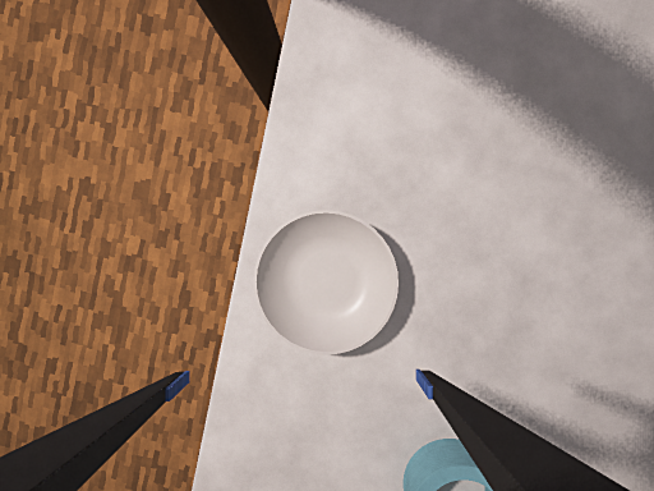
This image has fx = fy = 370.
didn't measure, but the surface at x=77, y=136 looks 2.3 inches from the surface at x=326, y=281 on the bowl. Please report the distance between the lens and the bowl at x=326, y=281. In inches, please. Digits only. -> 15.9
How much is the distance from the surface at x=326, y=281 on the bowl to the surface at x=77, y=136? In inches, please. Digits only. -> 41.9
